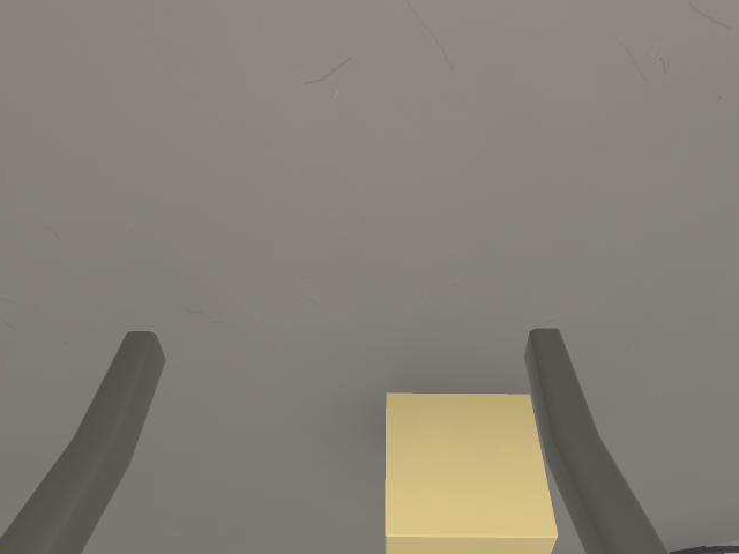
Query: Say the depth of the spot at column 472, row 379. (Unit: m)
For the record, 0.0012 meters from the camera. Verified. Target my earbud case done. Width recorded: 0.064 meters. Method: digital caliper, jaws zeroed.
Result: About 0.189 meters, going by the photo. Is 0.0012 meters a typo?
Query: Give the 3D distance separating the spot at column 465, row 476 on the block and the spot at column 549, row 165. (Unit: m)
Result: 0.088 meters
